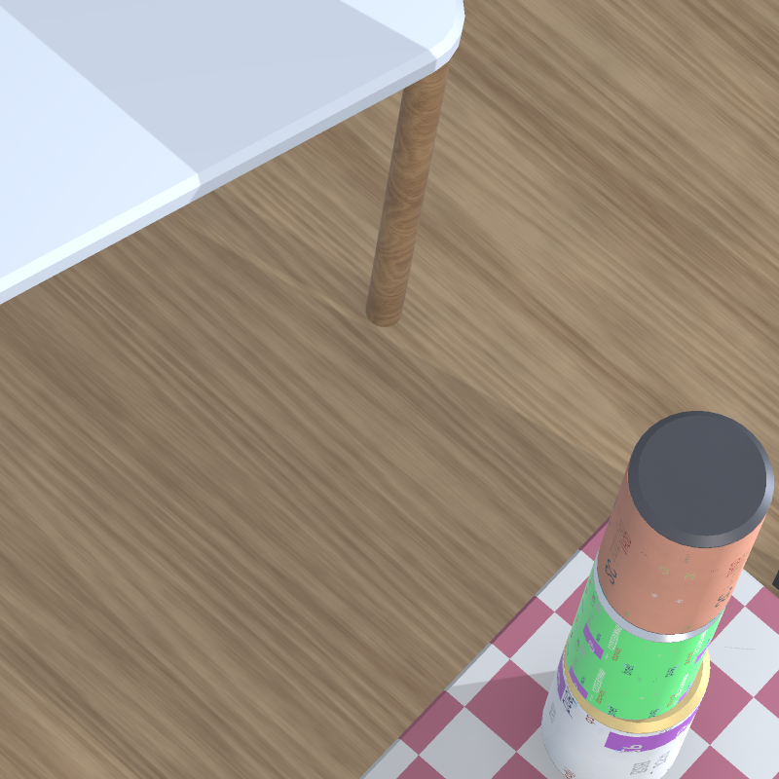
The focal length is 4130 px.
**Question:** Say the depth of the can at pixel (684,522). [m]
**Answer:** 1.83 meters

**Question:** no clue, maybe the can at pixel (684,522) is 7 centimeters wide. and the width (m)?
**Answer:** 0.06 meters

